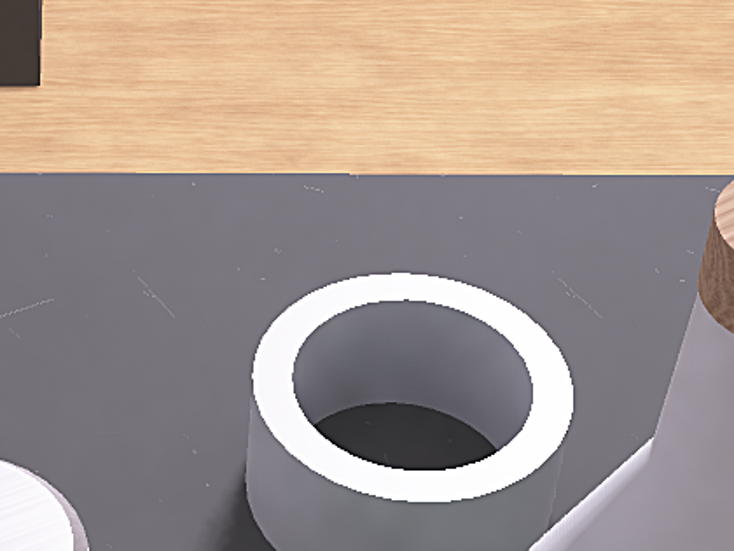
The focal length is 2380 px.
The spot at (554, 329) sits 0.843 m from the camera.
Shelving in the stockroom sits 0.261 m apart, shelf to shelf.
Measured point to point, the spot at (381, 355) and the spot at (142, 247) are 0.113 m apart.
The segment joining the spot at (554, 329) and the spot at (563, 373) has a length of 0.086 m.
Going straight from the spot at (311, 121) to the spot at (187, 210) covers 1.188 m.
